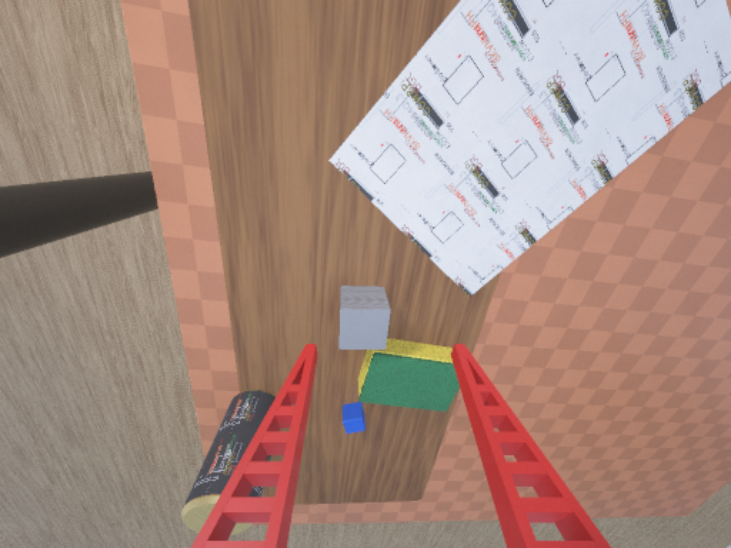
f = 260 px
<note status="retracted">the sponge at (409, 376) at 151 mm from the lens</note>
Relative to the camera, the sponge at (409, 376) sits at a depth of 301 mm.
